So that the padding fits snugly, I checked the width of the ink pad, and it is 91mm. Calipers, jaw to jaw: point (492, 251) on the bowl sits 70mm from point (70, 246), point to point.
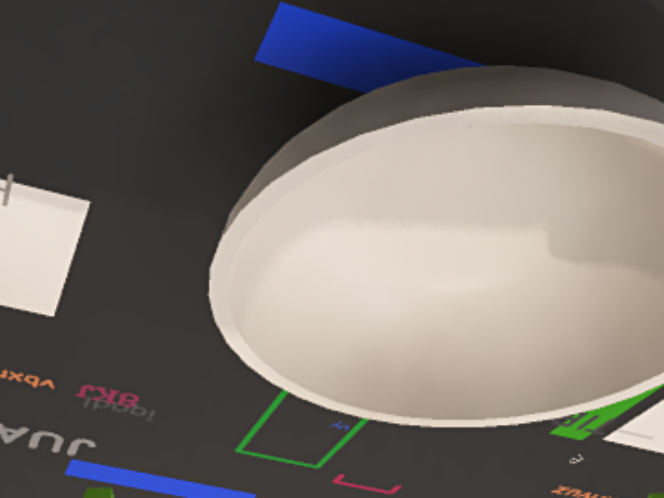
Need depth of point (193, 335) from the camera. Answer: It's 166mm away.
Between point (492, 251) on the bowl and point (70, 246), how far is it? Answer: I get 70mm.
